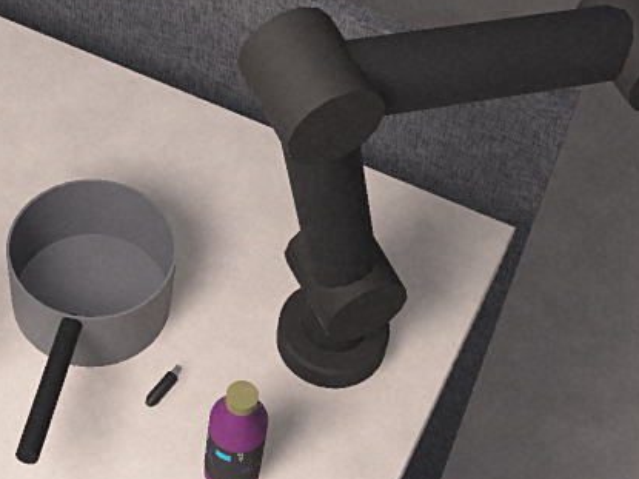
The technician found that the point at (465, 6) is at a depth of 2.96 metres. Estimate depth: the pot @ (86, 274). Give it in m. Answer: Relative to the camera, the pot @ (86, 274) sits at a depth of 1.65 metres.
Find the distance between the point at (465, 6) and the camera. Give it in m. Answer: The range from the camera to the point at (465, 6) is 2.96 metres.
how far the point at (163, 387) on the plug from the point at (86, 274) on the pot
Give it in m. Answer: As the crow flies, the point at (163, 387) on the plug to the point at (86, 274) on the pot is 0.15 metres.
